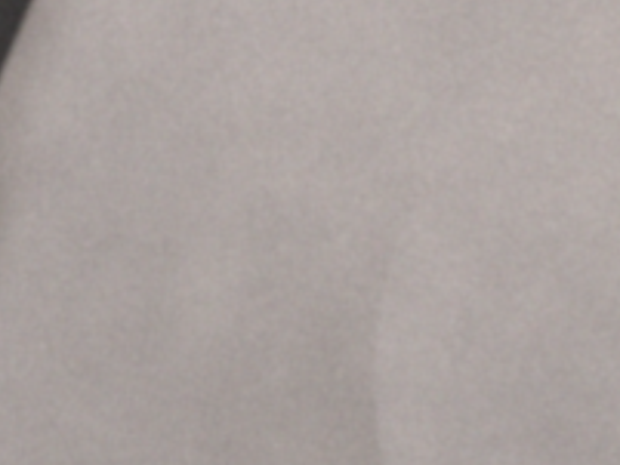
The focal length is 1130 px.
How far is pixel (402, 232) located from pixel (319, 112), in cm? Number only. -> 1.6
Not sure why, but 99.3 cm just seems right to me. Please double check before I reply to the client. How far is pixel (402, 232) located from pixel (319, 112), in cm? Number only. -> 1.6
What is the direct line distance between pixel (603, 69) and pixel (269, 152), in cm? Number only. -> 3.2
